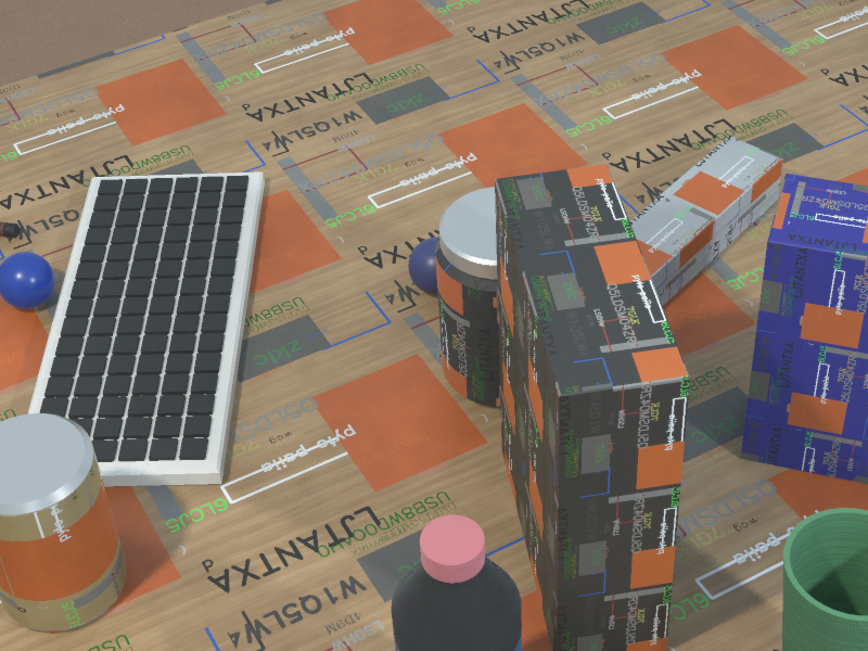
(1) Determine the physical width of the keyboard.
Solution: 13.4 cm
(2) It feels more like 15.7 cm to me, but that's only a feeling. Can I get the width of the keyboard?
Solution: 13.4 cm
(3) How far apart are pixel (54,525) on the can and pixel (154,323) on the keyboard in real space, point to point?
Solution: 24.8 cm
